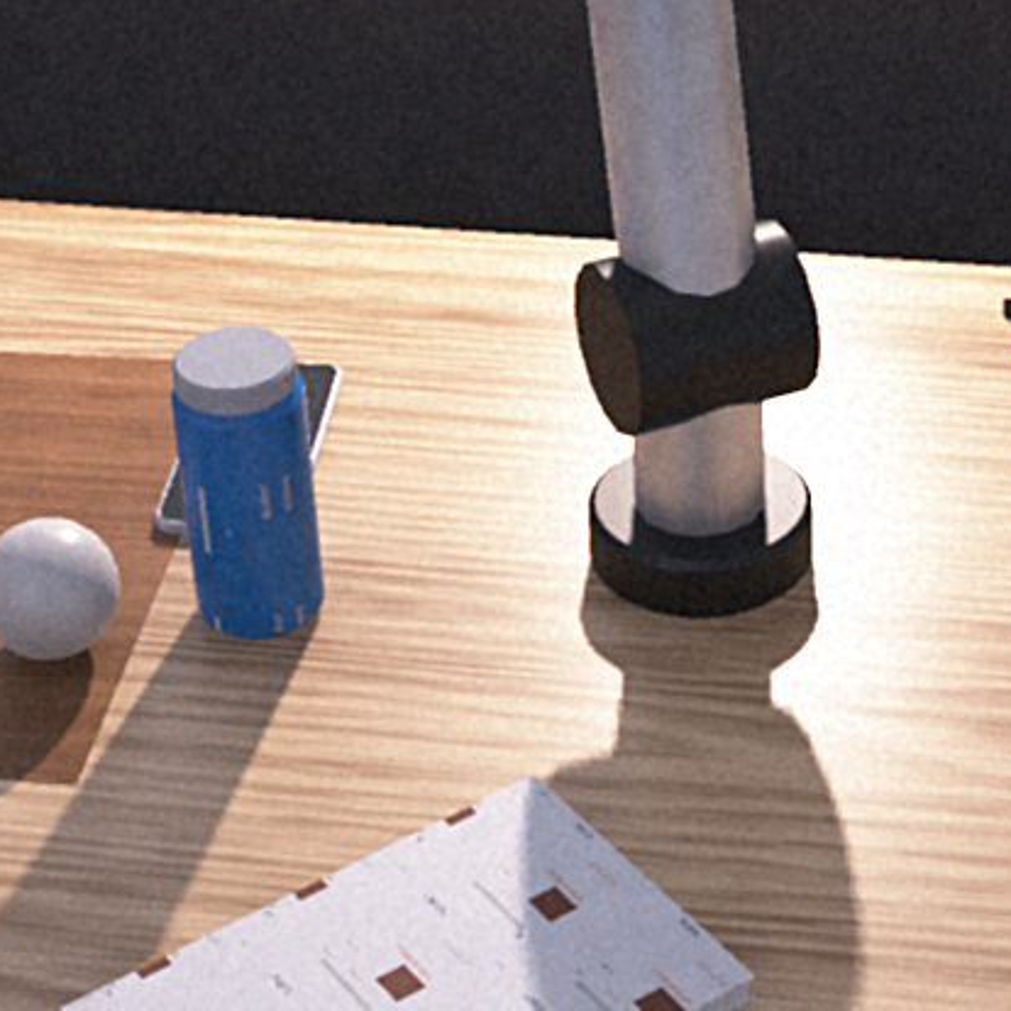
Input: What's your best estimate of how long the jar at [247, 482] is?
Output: 0.5ft.
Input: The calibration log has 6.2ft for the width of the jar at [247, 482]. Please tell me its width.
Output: That 6.2ft doesn't fit this picture. I'd estimate 0.2ft.
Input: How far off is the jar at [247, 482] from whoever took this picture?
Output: 4.9ft.
